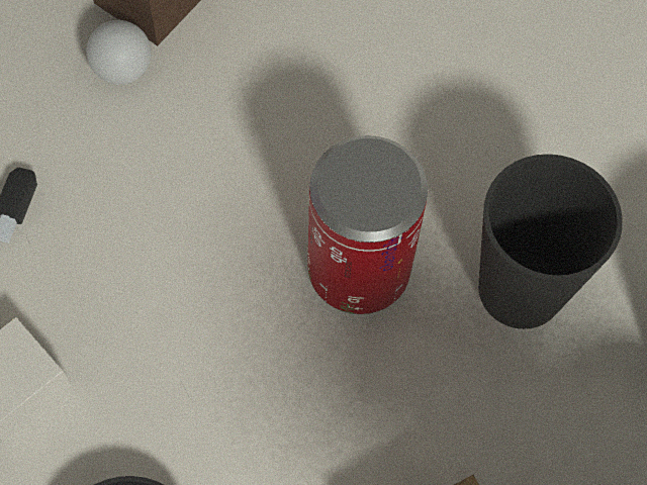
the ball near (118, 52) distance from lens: 0.844 m.
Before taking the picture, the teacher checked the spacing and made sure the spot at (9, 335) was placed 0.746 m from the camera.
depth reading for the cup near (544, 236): 0.782 m.
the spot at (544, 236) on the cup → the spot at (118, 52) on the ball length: 0.289 m.
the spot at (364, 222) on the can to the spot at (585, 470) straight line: 0.206 m.
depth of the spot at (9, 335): 0.746 m.
